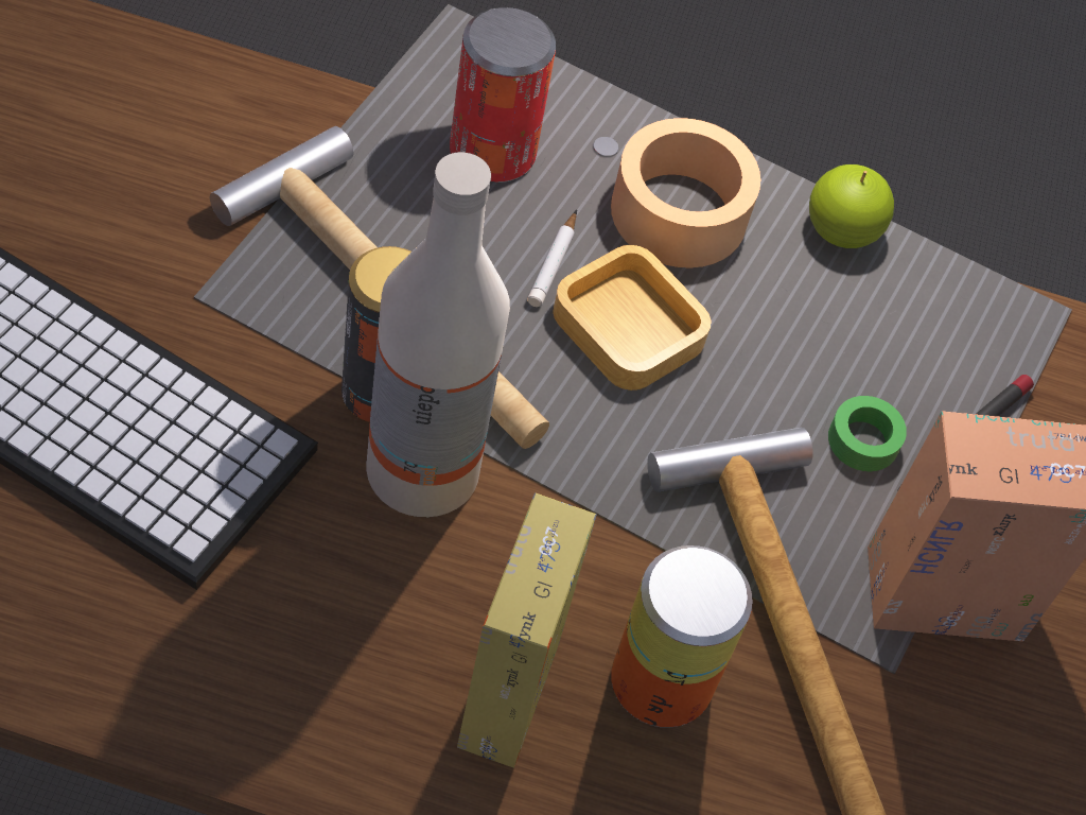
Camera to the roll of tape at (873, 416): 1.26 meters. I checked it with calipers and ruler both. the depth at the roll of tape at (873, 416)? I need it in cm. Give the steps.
Distance = 126.0 cm (your figure)
Answer: 126.0 cm
